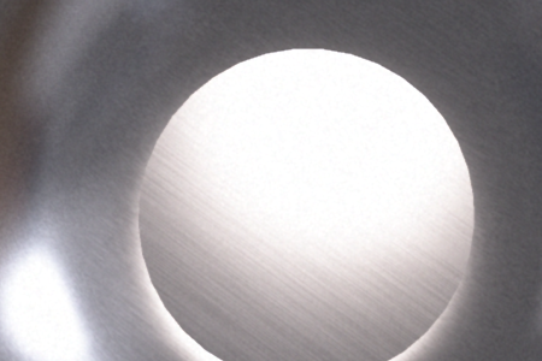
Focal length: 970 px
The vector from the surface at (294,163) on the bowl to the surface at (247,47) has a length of 1.2 inches.
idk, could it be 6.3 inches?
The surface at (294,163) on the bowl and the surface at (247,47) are 1.2 inches apart.
